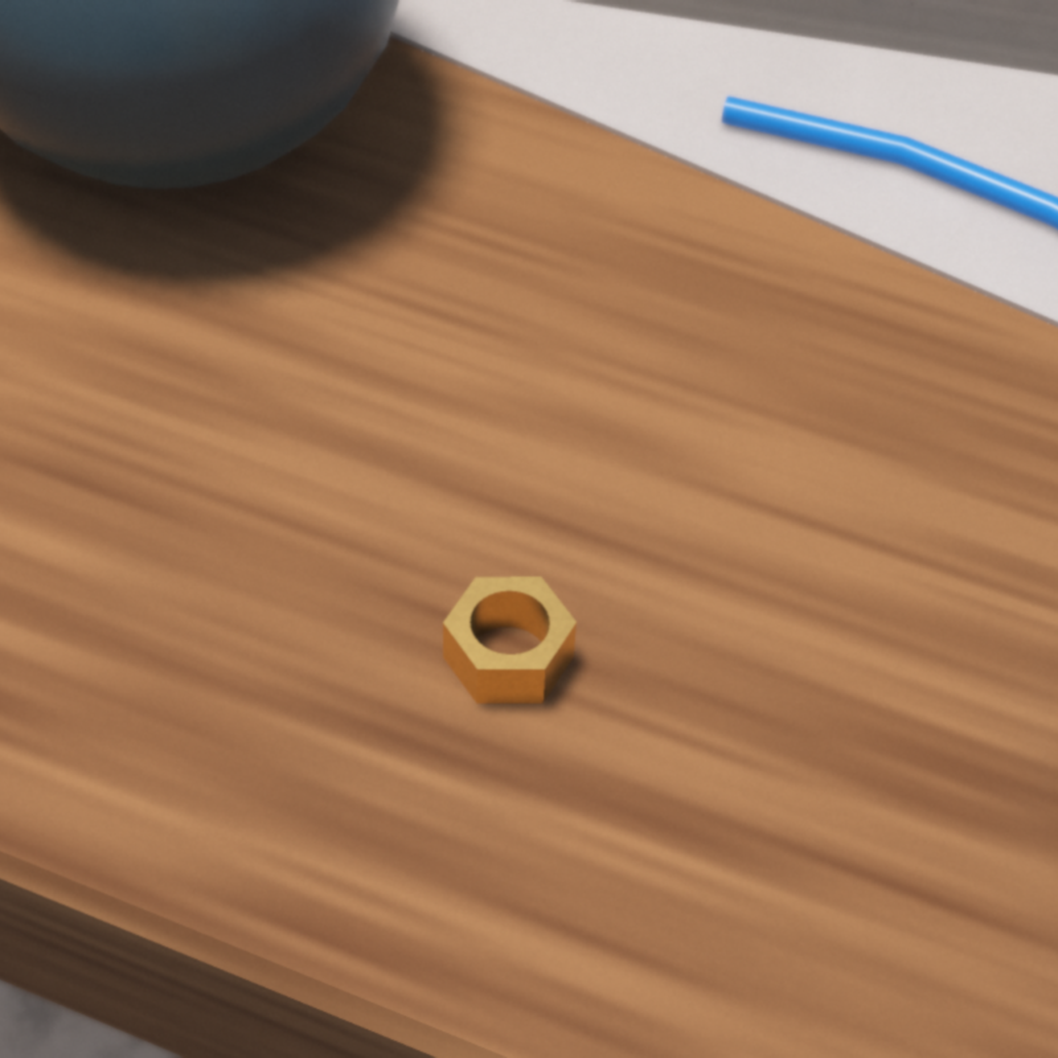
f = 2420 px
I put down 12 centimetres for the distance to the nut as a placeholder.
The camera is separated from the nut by 27 centimetres.
